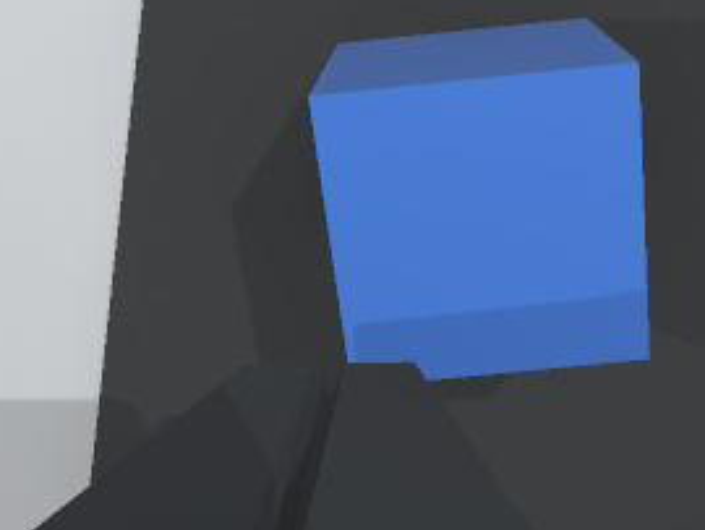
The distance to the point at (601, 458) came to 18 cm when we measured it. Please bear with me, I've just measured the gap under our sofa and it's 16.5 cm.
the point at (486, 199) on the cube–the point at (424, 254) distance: 1.1 cm
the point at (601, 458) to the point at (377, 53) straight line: 9 cm
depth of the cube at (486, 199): 12 cm
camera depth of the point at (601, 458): 18 cm
